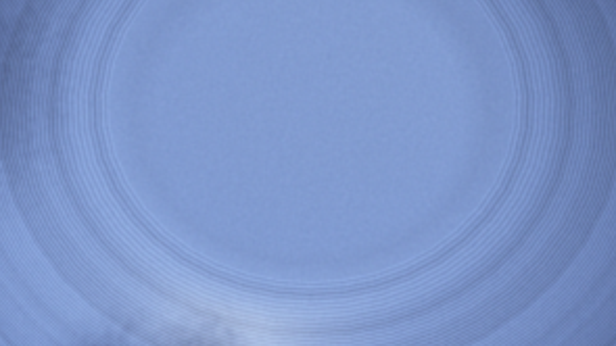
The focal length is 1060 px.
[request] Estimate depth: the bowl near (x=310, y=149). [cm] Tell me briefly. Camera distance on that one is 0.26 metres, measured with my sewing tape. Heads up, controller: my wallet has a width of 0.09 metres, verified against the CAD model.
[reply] That's given as 26 centimetres.
